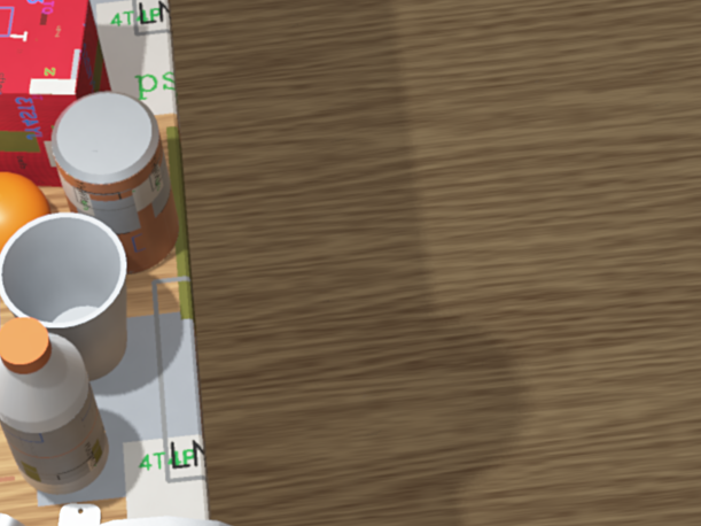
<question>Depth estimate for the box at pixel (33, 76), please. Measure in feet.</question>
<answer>4.8</answer>
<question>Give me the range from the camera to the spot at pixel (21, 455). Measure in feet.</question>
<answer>4.6</answer>
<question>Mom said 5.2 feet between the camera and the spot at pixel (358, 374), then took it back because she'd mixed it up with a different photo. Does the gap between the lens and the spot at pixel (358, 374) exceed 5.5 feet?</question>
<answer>yes</answer>
